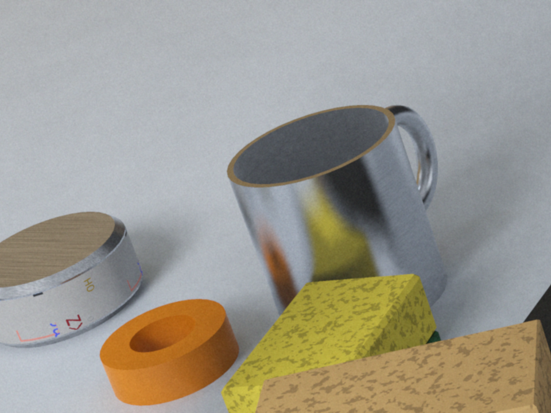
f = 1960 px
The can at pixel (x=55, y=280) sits 95.4 cm from the camera.
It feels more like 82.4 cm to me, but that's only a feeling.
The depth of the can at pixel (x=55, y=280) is 95.4 cm.
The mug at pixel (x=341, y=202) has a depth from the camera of 83.8 cm.
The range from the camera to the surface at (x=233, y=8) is 139.2 cm.
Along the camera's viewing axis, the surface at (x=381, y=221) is 84.7 cm out.
